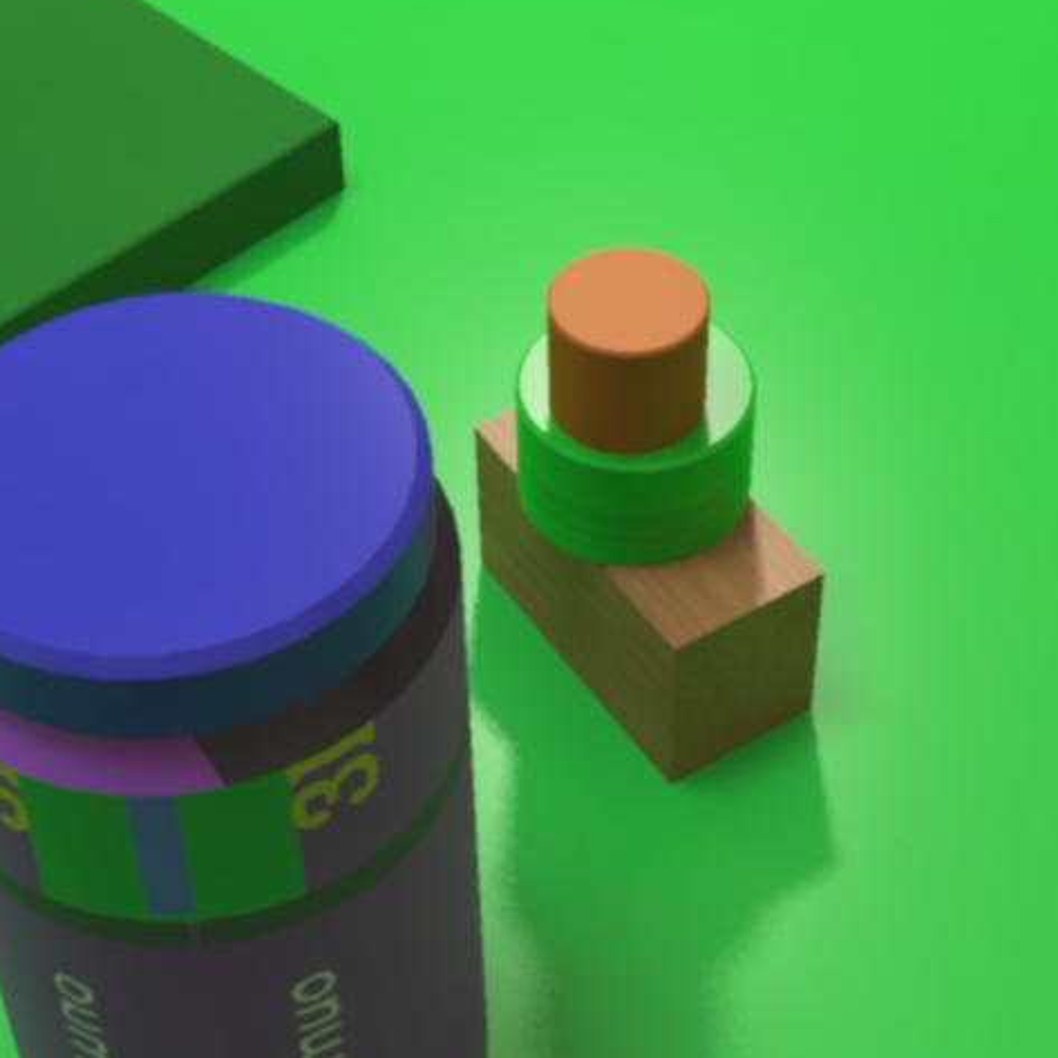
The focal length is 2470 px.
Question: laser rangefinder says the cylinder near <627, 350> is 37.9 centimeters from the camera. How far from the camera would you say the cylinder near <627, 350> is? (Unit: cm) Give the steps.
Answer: Distance = 37.9 cm, as given
So the depth is 37.9 cm.
